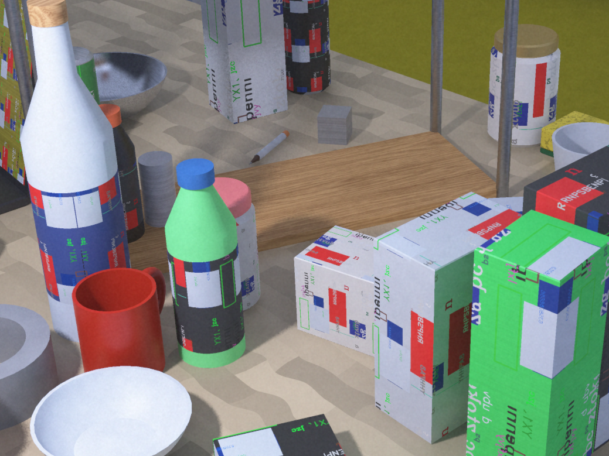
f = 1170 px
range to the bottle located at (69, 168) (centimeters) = 94.8
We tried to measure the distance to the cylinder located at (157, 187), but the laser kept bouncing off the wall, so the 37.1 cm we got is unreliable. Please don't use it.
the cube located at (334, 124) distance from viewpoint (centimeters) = 134.9
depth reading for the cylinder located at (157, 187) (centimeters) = 116.2
